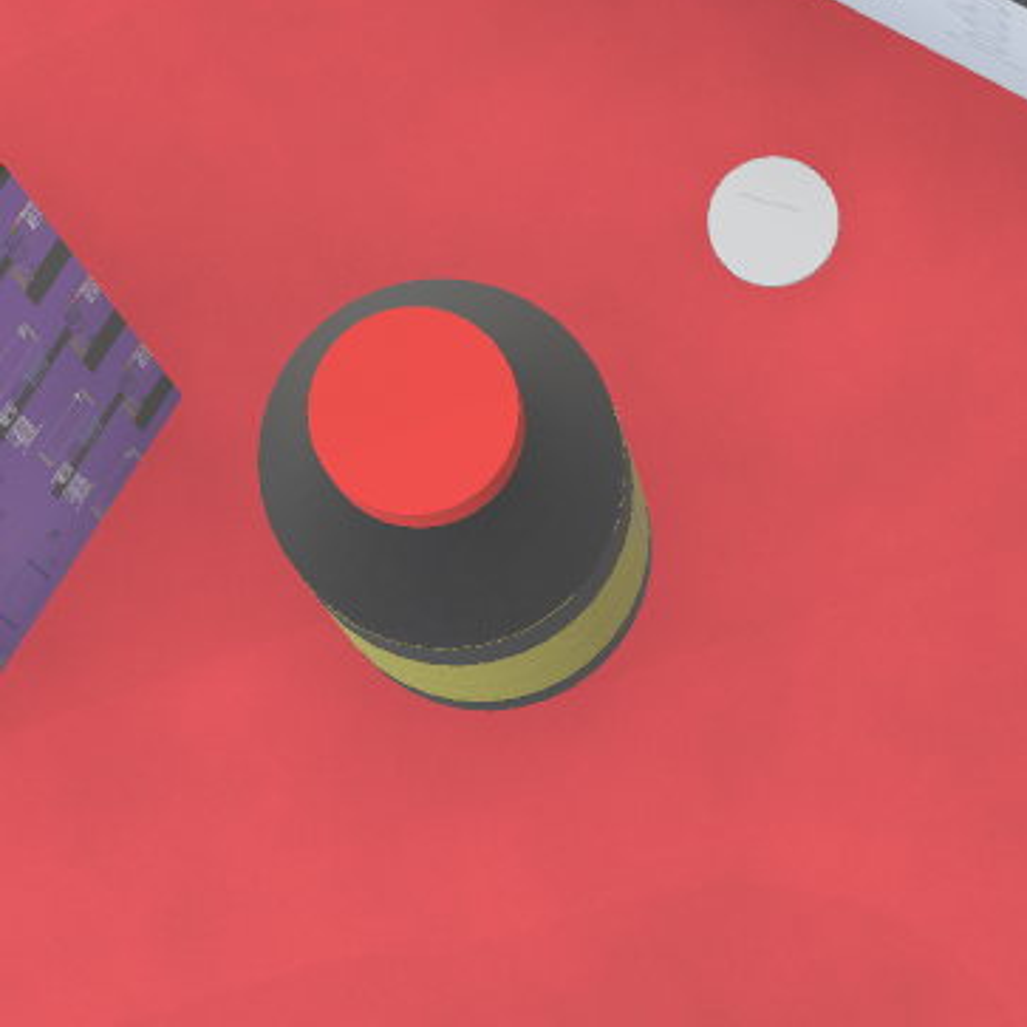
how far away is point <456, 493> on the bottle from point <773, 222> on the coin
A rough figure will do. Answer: My estimate is 16 centimeters.
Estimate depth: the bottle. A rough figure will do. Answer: Depth: 89 centimeters.
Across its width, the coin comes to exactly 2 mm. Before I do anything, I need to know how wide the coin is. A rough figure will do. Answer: 2 mm can't be right. It looks like about 2 centimeters.
